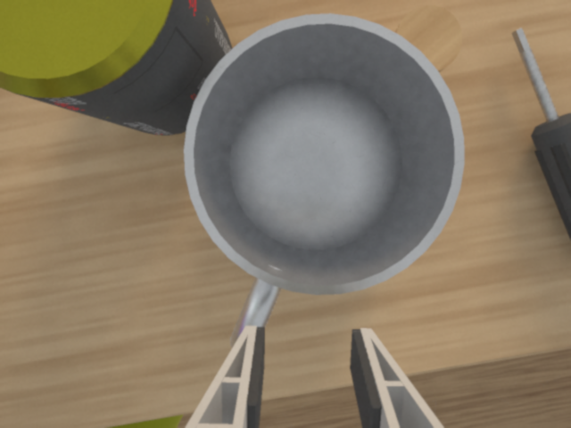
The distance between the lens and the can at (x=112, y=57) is 5.1 inches.
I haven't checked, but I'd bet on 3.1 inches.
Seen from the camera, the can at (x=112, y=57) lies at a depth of 5.1 inches.
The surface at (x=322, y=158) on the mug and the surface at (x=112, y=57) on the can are 5.2 inches apart.
